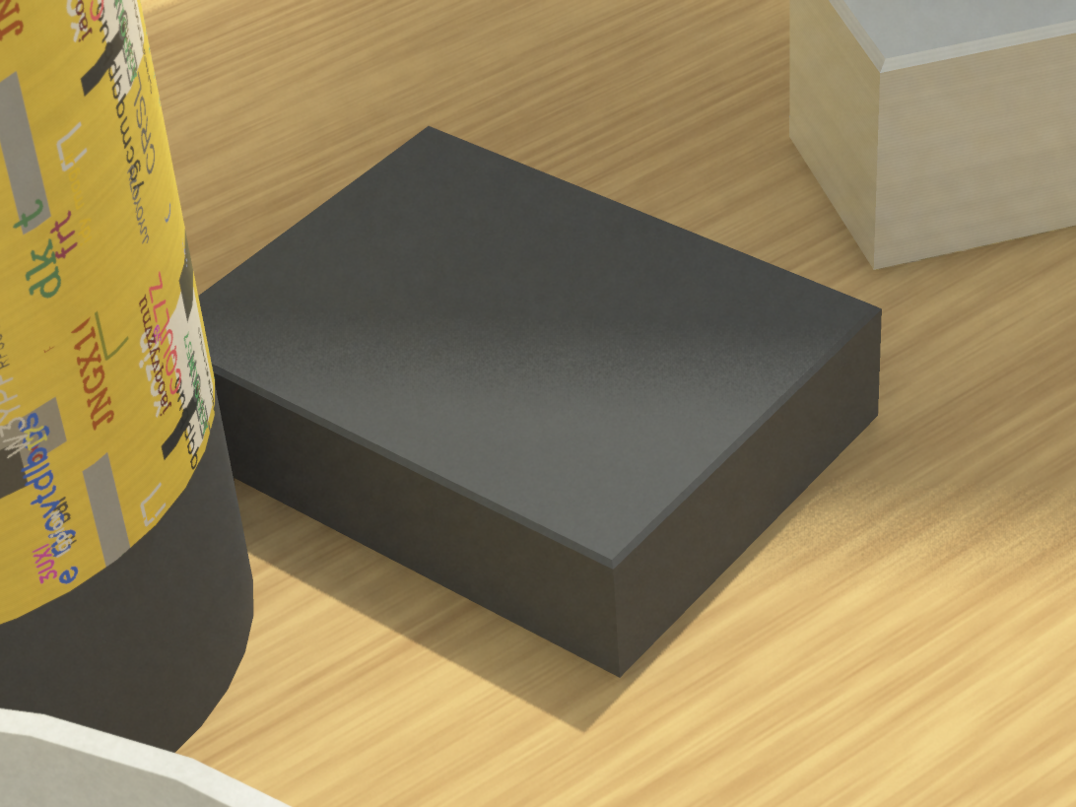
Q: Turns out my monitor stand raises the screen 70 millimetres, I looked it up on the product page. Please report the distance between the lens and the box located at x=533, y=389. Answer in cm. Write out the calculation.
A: True size ~ 9.5 cm
Opposite edges: (269, 243), (784, 510)
Apparent size = sqrt((784 - 269)**2 + (510 - 243)**2) = 580 px
Focal length ~ 2460 px
Distance = focal length * true size / apparent size = 2460 * 9.5 / 580 = 40.3 cm
